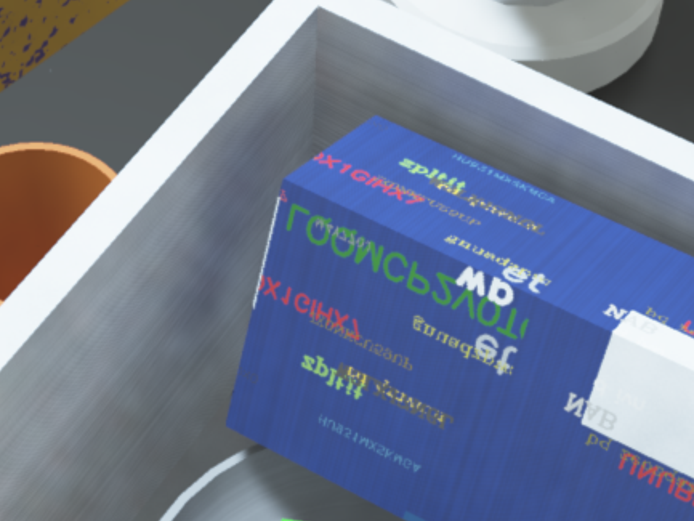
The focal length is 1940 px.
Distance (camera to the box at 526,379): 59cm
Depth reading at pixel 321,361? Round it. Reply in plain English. The depth of pixel 321,361 is 62cm.
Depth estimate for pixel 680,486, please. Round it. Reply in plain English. The range from the camera to pixel 680,486 is 58cm.
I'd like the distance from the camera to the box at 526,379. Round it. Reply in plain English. The box at 526,379 has a depth from the camera of 59cm.
